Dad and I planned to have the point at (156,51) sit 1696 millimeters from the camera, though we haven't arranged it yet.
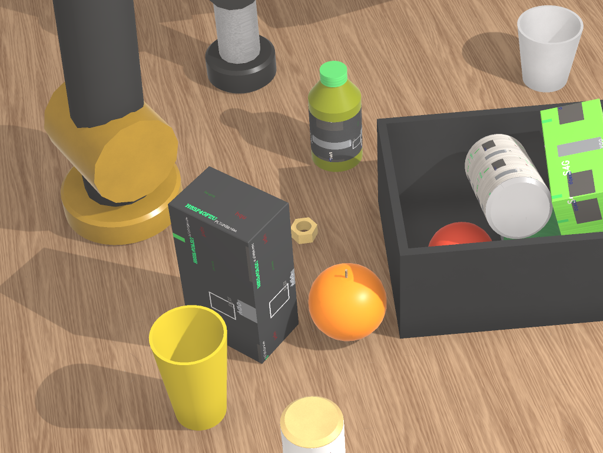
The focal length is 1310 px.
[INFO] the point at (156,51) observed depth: 1674 millimeters
